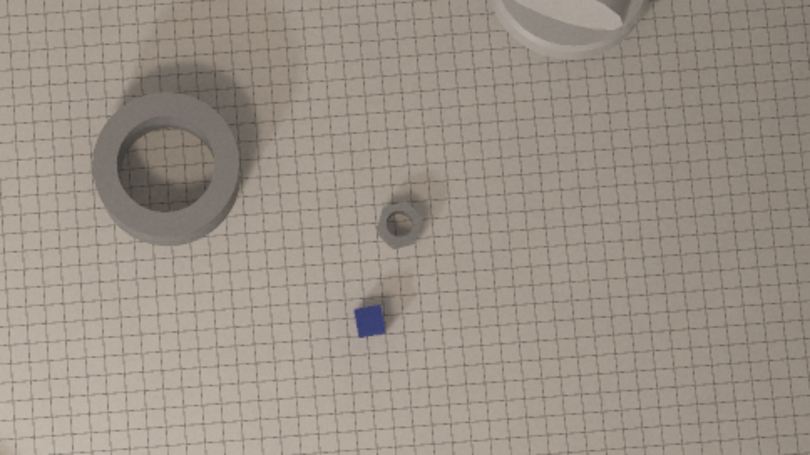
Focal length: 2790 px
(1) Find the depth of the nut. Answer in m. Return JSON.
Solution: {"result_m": 2.18}
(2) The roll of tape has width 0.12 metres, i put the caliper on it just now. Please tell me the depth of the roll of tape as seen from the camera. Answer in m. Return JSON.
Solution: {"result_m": 2.29}
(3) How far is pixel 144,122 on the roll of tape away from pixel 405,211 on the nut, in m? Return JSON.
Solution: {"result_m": 0.23}
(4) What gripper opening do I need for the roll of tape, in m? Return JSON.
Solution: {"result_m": 0.12}
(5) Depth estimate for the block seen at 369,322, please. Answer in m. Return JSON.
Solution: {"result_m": 2.27}
